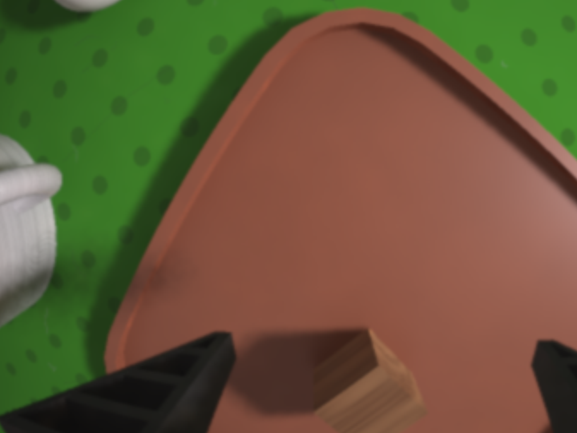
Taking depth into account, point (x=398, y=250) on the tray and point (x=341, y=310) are 0.03 m apart.
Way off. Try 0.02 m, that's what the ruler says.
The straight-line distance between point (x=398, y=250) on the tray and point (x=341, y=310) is 0.02 m.
